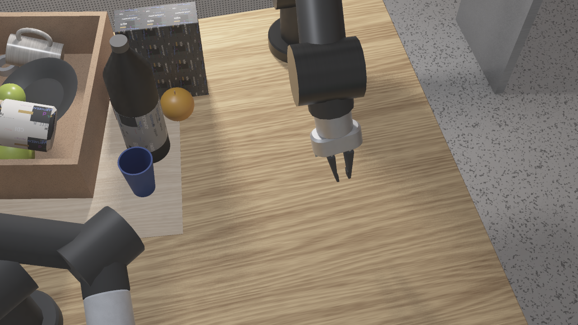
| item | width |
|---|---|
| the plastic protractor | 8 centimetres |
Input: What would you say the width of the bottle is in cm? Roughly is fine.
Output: 8 centimetres
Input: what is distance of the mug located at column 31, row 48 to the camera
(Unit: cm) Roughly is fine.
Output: 142 centimetres
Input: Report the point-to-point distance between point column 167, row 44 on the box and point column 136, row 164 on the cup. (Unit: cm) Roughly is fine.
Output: 25 centimetres
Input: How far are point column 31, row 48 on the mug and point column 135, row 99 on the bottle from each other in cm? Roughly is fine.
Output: 39 centimetres
